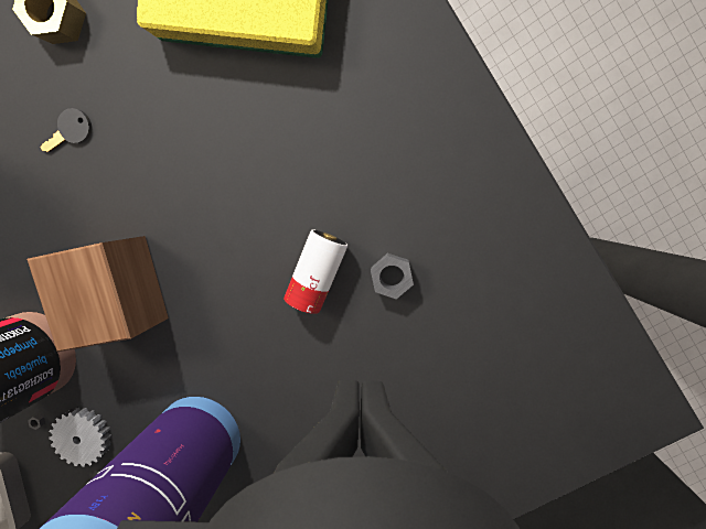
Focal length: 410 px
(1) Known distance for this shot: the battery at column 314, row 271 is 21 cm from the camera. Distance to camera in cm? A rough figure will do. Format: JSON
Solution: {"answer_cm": 21}
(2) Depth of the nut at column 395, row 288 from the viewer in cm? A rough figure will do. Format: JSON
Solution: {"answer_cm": 22}
